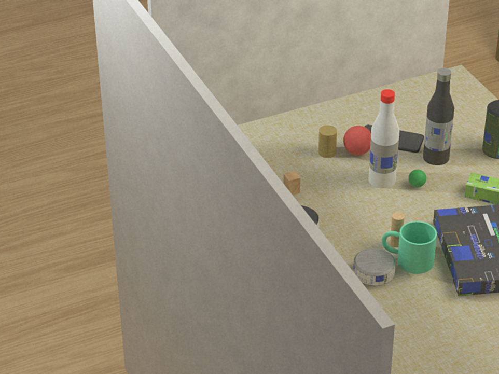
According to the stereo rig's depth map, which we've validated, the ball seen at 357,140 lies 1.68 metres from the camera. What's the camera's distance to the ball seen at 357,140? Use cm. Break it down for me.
Depth = 168.0 cm (from the question)
So the depth is 168.0 cm.
